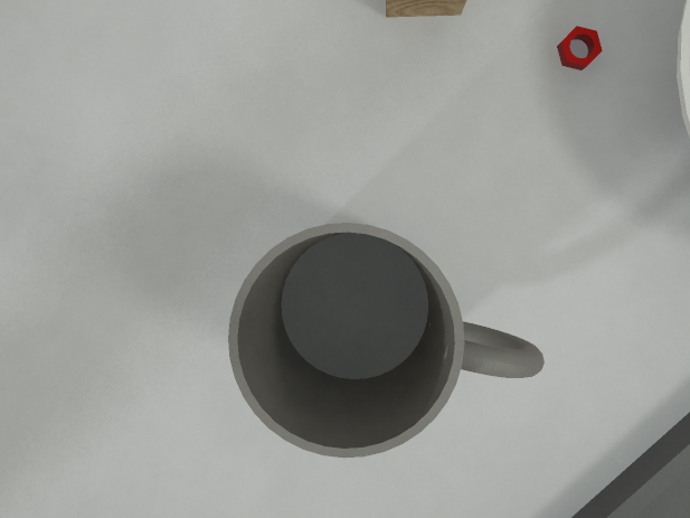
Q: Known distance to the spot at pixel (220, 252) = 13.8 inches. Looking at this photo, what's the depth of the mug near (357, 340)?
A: The distance between the lens and the mug near (357, 340) is 13.6 inches.
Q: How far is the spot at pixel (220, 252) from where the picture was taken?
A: In camera coordinates, the spot at pixel (220, 252) has a depth of 13.8 inches.
